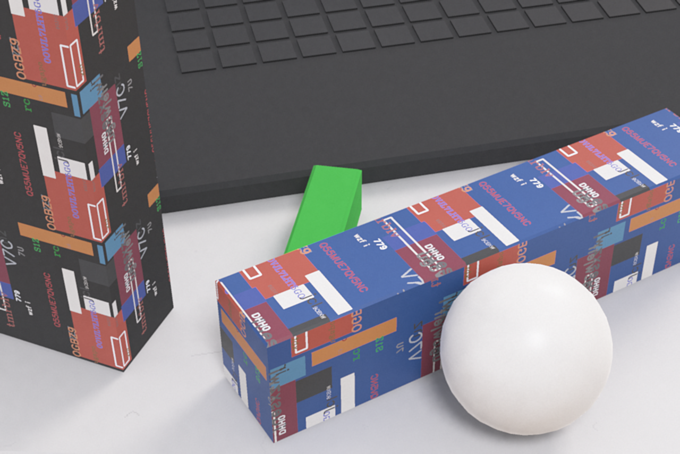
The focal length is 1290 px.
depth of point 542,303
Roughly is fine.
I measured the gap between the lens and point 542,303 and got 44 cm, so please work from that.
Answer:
44 cm.
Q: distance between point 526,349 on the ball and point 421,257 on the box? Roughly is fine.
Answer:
6 cm.
